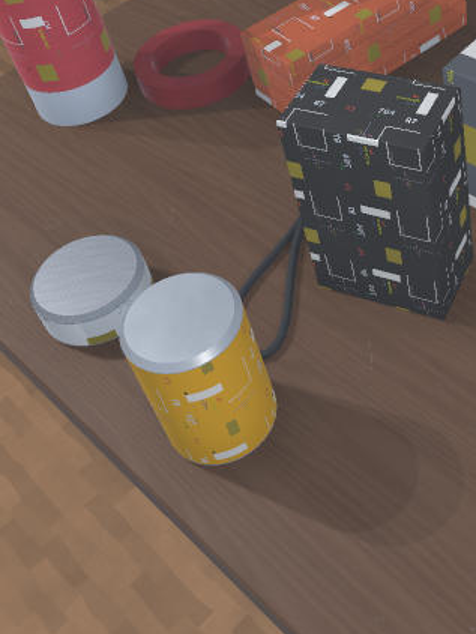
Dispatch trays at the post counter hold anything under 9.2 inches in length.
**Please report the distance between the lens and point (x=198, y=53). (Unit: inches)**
36.1

